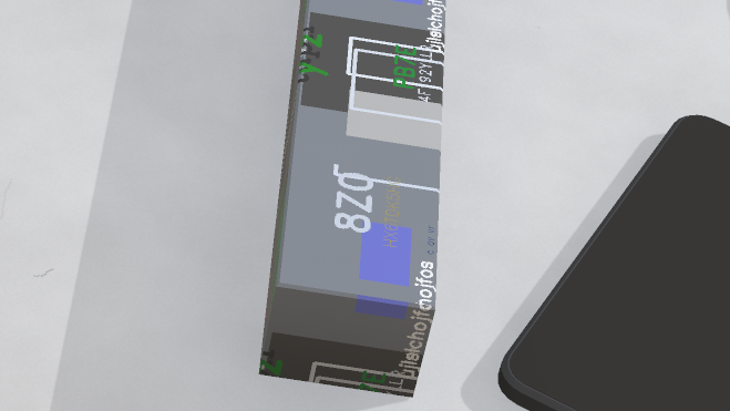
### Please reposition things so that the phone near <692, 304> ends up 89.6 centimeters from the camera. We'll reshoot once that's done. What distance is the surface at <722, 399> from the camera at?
66.9 centimeters

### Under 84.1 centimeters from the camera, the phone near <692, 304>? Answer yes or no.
yes

